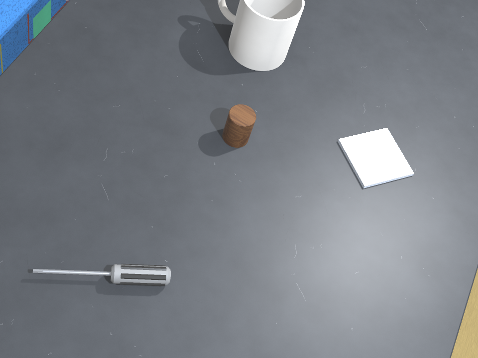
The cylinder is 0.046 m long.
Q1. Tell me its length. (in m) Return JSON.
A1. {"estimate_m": 0.046}

